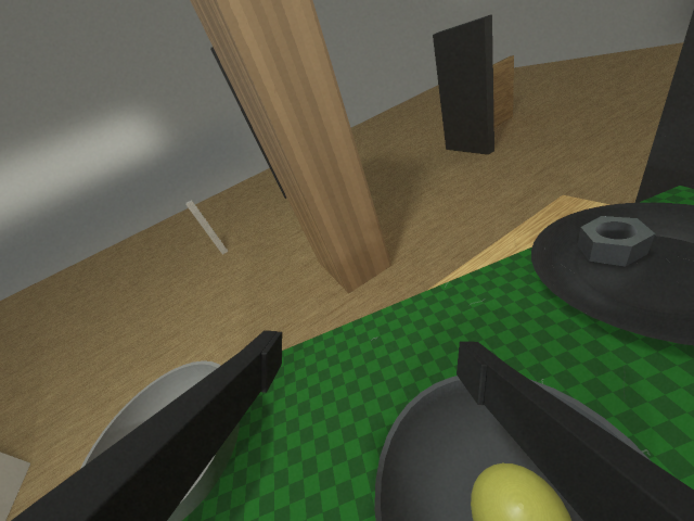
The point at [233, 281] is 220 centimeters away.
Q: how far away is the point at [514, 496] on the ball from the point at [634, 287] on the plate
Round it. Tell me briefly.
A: I get 21 centimeters.
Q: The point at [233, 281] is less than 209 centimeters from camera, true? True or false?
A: False.
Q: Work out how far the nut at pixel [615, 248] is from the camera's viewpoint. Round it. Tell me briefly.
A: It's 24 centimeters away.
